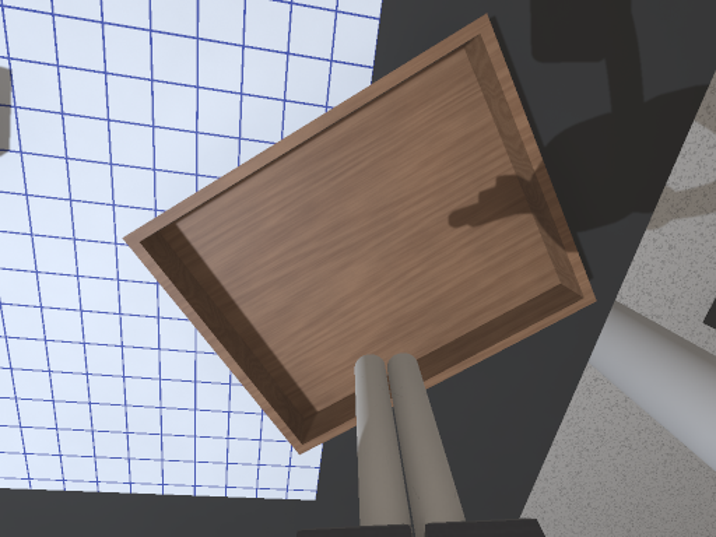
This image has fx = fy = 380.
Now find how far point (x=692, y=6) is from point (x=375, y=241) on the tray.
Roughly 0.223 meters.
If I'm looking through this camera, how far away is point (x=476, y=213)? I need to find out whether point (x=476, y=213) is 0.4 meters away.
Roughly 0.242 meters.
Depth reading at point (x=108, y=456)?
Roughly 0.284 meters.
